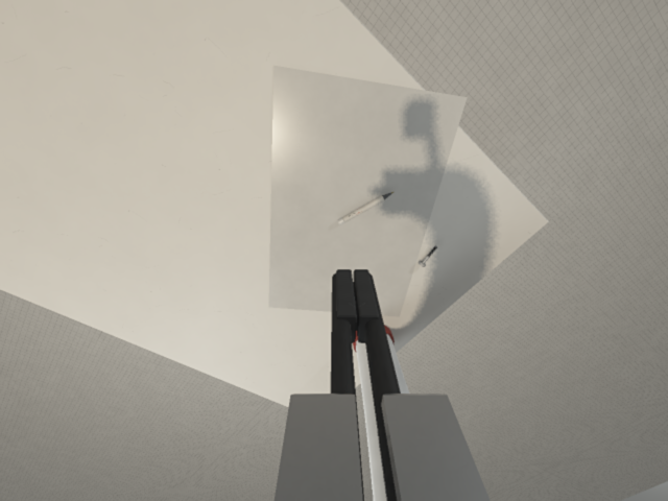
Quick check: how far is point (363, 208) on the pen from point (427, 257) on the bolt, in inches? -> Approximately 6.2 in.
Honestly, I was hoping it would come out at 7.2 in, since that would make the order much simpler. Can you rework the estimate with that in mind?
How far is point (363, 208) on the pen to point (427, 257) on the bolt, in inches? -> I'd say 6.2 in.
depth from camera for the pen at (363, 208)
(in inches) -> I'd say 16.4 in.
